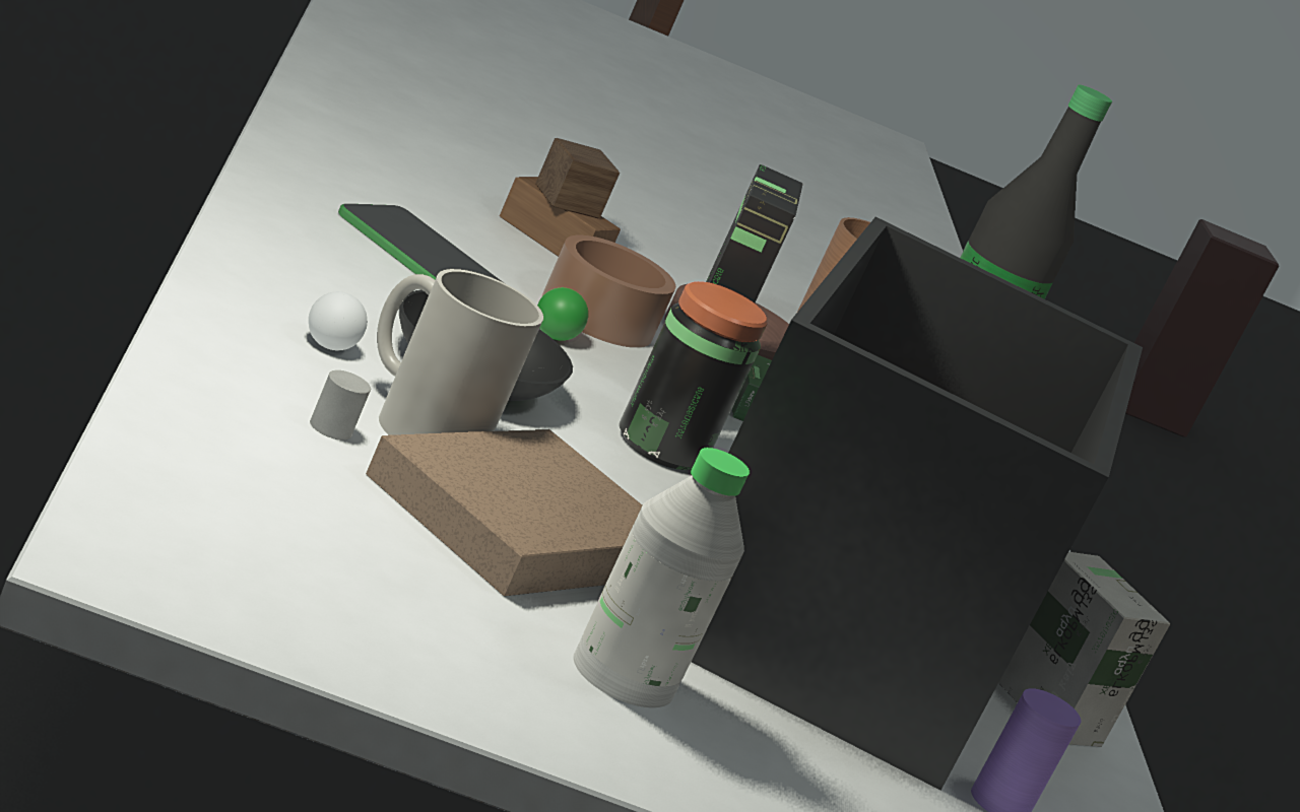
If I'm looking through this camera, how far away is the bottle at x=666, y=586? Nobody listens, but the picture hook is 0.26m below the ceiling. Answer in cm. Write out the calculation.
Actual span ≈ 15.3 cm
Edges: (613, 696), (728, 454)
Span in pixels = √((728 − 613)² + (696 − 454)²) = 268 px
Focal length ≈ 2580 px
Depth = focal length × actual span ÷ span in pixels = 2580 × 15.3 ÷ 268 = 147.3 cm
